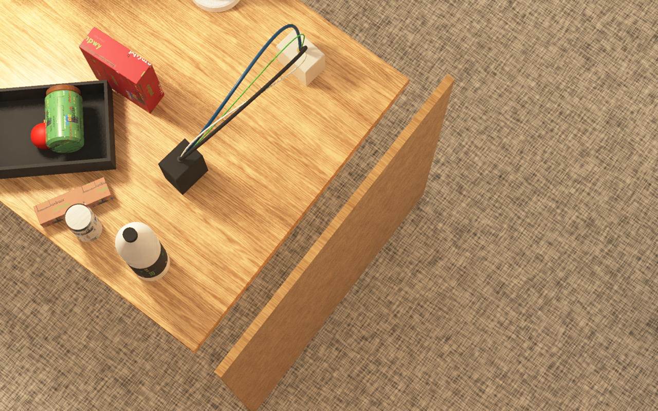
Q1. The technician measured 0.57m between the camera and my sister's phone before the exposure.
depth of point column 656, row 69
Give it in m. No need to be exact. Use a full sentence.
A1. The range from the camera to point column 656, row 69 is 4m.

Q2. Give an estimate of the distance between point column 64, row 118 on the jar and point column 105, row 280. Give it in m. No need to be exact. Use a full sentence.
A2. The Euclidean distance from point column 64, row 118 on the jar to point column 105, row 280 measures 0.4m.

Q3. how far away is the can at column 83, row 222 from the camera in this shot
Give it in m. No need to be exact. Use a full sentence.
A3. The z-distance from the camera to the can at column 83, row 222 is 2.8m.

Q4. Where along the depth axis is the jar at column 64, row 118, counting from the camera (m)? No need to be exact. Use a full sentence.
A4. The jar at column 64, row 118 sits 2.9m from the camera.

